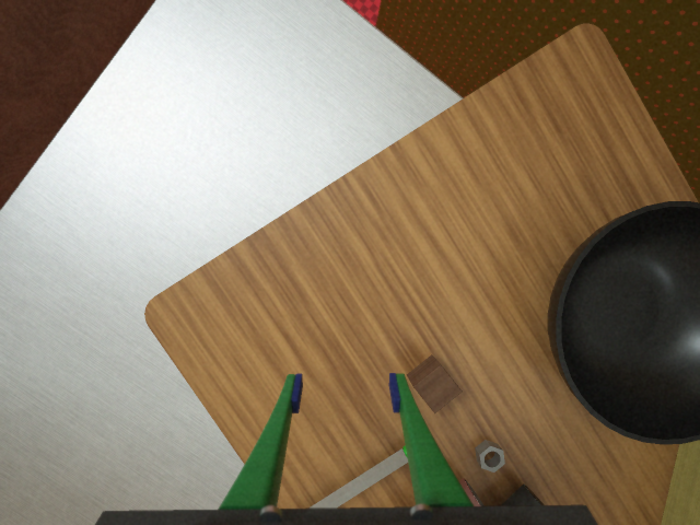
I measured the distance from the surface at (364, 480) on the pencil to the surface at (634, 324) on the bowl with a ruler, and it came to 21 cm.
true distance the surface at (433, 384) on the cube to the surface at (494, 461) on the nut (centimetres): 7.9
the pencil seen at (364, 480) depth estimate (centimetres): 24.4
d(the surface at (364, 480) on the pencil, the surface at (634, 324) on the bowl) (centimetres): 21
